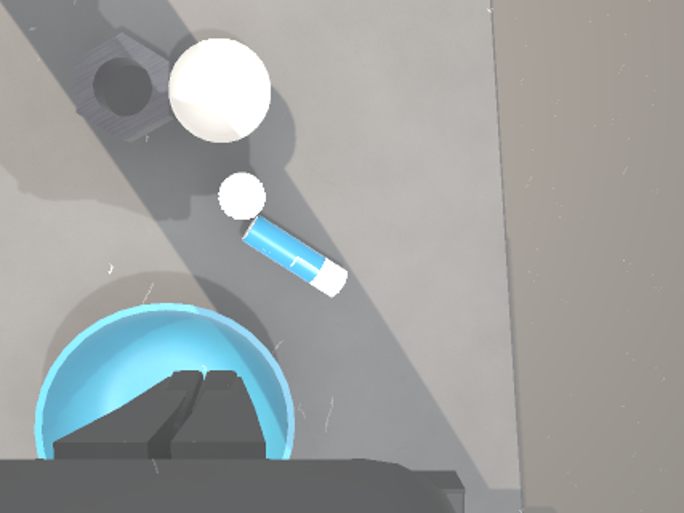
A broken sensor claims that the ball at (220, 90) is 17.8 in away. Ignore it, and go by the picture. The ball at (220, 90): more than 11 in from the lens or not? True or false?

false

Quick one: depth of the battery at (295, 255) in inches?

10.2

